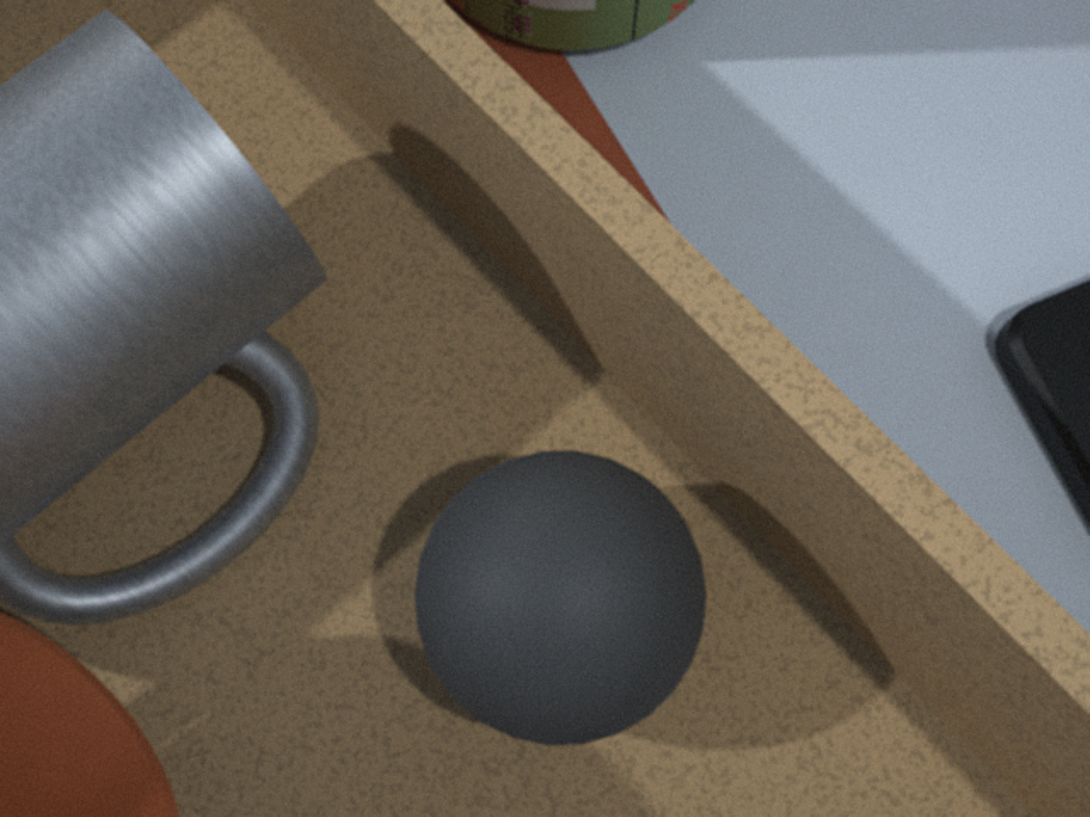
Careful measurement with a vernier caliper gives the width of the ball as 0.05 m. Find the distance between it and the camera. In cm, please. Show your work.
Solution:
Real size = 5.0 cm (from the question)
Endpoints: (416, 598), (705, 598)
Size in the image = 705 - 416 = 289 px
Focal length ≈ 1090 px
Depth = focal length * real size / size in the image = 1090 * 5.0 / 289 = 18.9 cm
